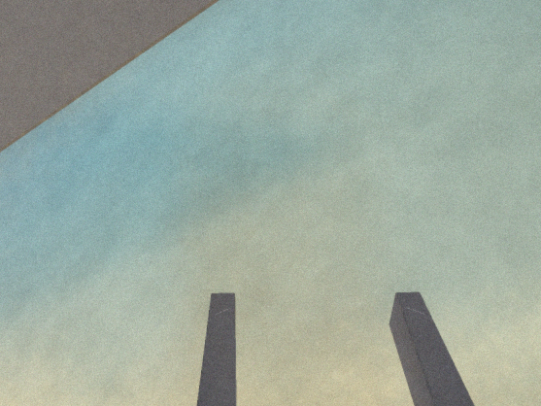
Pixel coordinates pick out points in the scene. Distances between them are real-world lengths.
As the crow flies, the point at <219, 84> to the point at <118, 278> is 30.2 centimetres.
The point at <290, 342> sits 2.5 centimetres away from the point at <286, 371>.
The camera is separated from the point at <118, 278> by 66.7 centimetres.
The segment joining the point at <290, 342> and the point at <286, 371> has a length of 2.5 centimetres.
